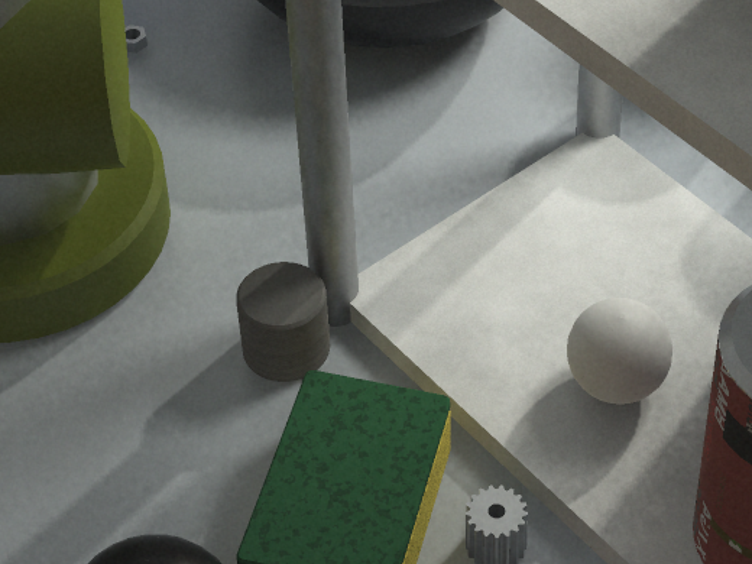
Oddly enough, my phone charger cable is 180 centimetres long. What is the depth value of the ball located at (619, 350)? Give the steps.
Physical span ≈ 4.1 cm
Edges: (567, 350), (671, 350)
Apparent span = 671 − 567 = 104 px
Focal length ≈ 1910 px
Depth = focal length × physical span / apparent span = 1910 × 4.1 / 104 = 75.3 cm
